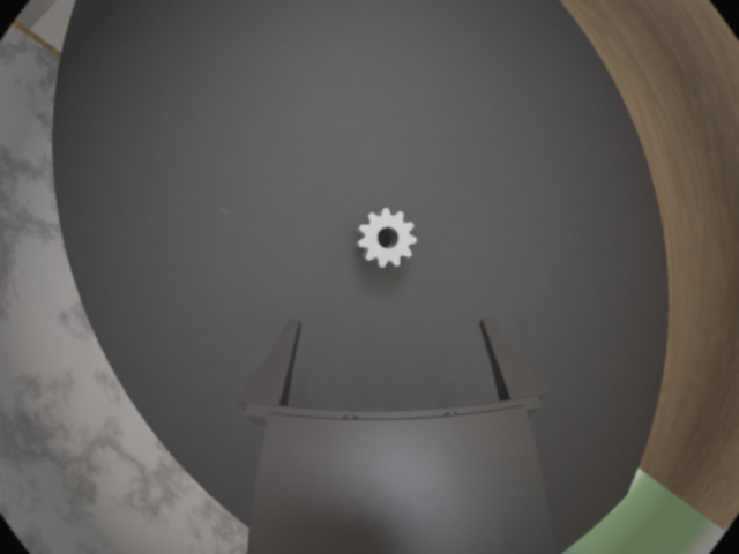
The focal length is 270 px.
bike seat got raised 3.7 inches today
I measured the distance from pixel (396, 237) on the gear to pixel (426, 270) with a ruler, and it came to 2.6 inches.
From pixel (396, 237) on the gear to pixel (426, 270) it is 2.6 inches.
